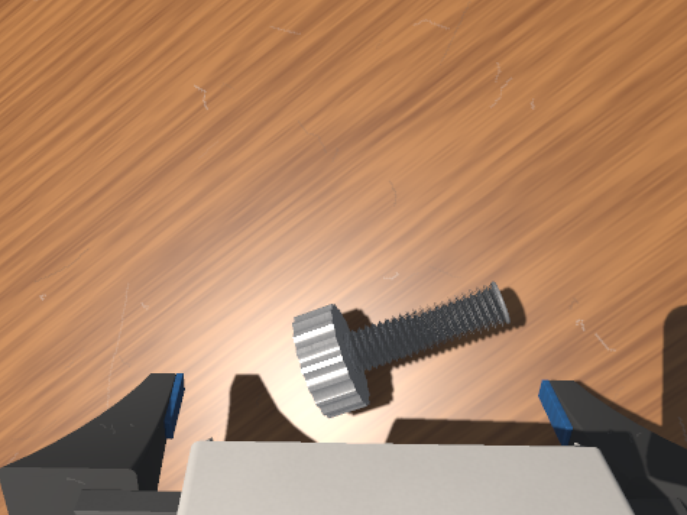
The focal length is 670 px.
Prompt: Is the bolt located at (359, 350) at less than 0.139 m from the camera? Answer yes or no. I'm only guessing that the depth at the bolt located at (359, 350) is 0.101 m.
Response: no

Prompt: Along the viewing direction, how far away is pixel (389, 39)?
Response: 0.211 m

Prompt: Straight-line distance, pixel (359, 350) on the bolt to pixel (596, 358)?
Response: 0.063 m

